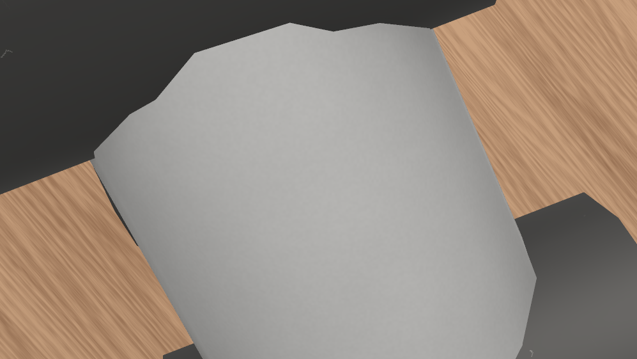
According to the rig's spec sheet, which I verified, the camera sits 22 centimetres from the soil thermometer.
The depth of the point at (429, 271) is 20 centimetres.
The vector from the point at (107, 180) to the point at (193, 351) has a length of 5 centimetres.
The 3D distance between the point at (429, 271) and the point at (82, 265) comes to 36 centimetres.
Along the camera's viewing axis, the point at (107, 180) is 21 centimetres out.
